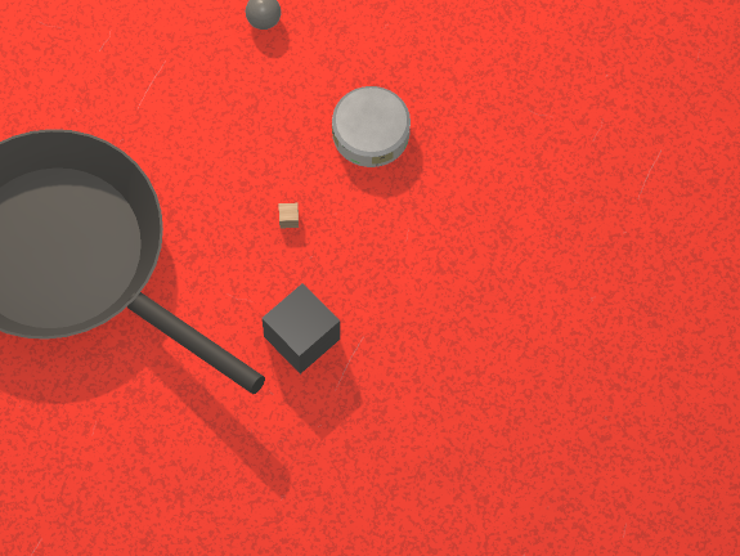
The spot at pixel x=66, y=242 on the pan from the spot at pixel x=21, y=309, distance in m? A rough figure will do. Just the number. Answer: 0.1
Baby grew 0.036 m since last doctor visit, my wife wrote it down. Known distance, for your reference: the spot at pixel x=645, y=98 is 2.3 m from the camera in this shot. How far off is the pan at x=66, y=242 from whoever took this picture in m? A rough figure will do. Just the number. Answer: 2.2
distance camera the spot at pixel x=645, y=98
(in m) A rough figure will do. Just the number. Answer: 2.3
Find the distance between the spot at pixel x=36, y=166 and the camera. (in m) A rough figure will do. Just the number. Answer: 2.3
